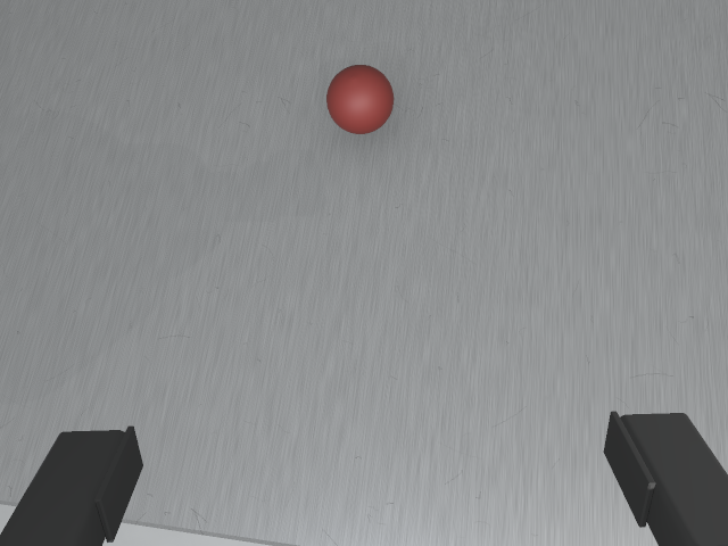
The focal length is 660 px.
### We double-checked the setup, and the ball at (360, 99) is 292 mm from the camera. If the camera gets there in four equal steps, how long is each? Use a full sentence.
That comes to 73 mm.

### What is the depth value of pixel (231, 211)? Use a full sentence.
Pixel (231, 211) is at a depth of 316 mm.

